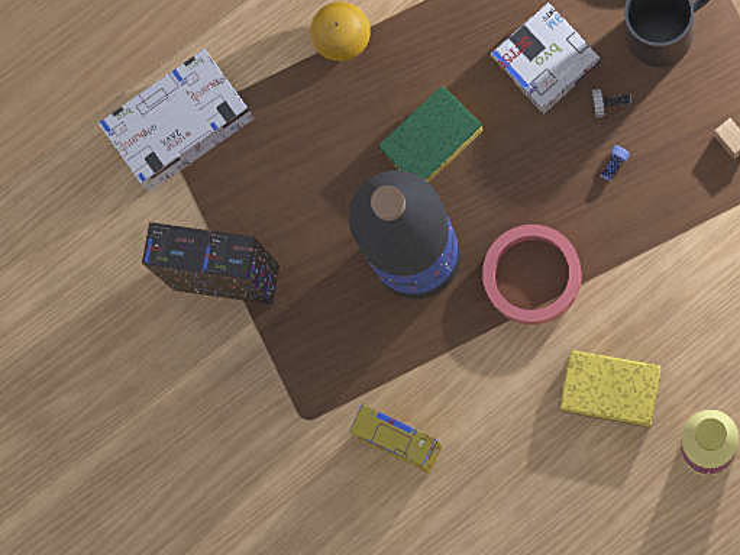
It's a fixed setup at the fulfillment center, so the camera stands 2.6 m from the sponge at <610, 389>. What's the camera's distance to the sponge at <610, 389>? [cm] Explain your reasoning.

Distance from the camera ≈ 260.0 cm (given)
No estimate is needed, so the answer is 260.0 cm.
